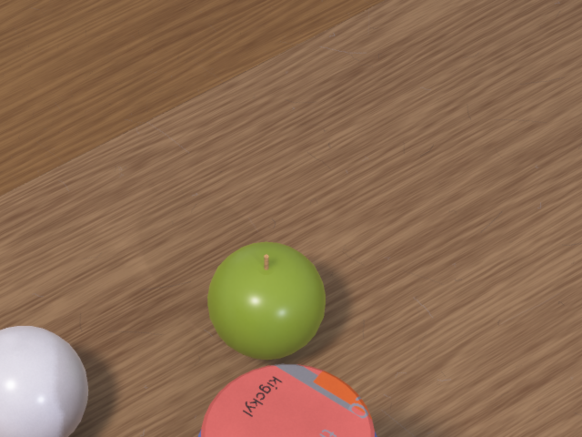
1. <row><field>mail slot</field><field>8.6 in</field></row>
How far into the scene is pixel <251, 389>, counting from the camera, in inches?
38 in.
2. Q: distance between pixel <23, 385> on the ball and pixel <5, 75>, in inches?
49.1 in.
